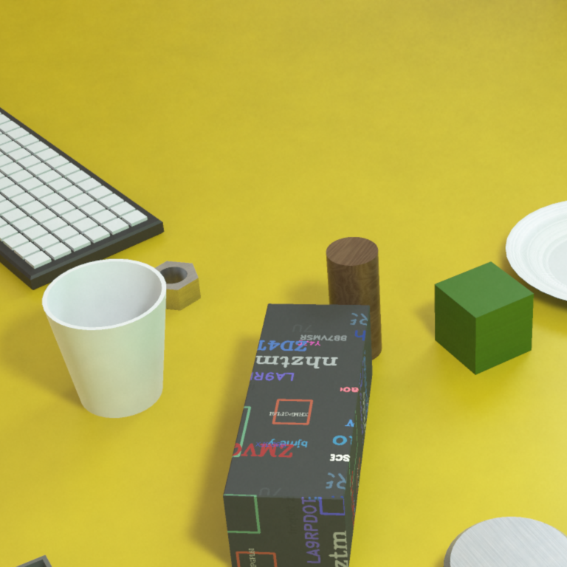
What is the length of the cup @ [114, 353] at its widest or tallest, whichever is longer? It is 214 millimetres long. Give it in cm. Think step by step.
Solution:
Actual size = 21.4 cm, as given
Answer: 21.4 cm
